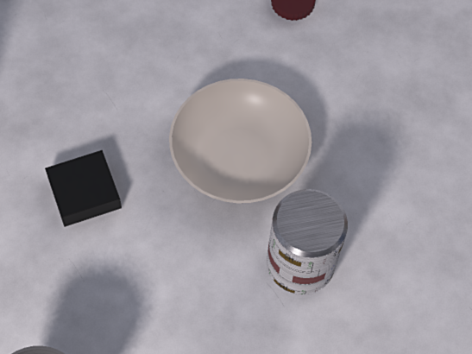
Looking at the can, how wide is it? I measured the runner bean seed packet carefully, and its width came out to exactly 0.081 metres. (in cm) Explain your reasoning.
Depth ≈ 95.9 cm
Endpoints: (270, 234), (341, 248)
Apparent size = sqrt((341 - 270)^2 + (248 - 234)^2) = 72 px
Focal length ≈ 980 px
Physical size = depth * apparent size / focal length = 95.9 * 72 / 980 = 7.0 cm
